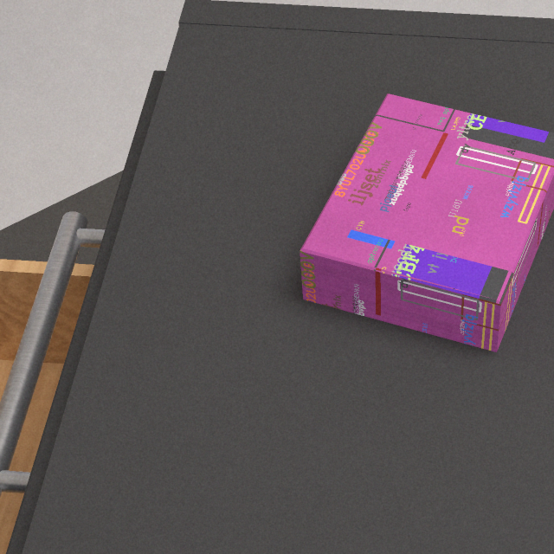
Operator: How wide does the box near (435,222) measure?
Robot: 3 inches
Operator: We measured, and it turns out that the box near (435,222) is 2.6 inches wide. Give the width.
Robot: 2.6 inches
